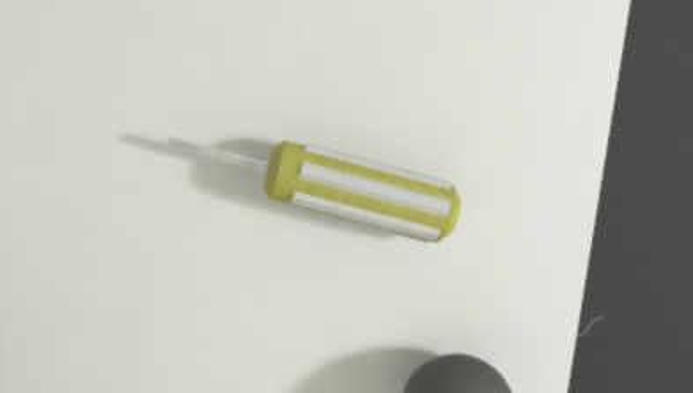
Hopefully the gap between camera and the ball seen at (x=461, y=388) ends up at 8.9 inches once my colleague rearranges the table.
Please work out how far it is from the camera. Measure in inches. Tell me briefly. 10.4 inches.
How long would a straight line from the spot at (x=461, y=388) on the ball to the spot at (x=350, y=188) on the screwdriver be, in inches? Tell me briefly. I get 3 inches.
